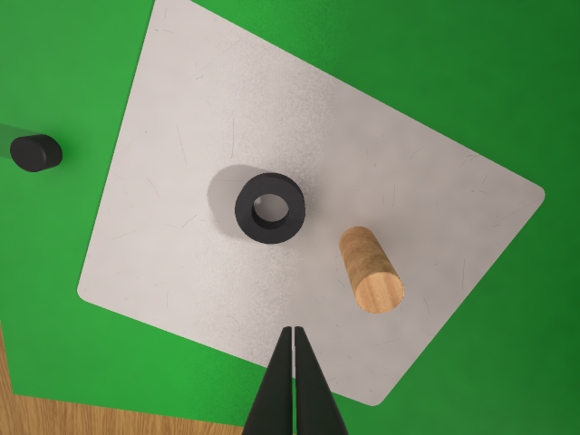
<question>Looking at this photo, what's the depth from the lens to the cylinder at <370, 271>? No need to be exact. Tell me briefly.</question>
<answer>Roughly 8 inches from the viewpoint.</answer>
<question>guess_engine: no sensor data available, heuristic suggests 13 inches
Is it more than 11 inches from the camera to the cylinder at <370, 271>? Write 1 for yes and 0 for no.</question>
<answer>0</answer>
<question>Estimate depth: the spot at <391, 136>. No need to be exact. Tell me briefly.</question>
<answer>10 inches or so.</answer>
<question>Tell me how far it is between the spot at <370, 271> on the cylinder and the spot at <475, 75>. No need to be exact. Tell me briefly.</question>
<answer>About 7 inches apart.</answer>
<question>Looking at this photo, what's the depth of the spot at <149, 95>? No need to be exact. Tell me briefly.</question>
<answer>Estimated at 10 inches.</answer>
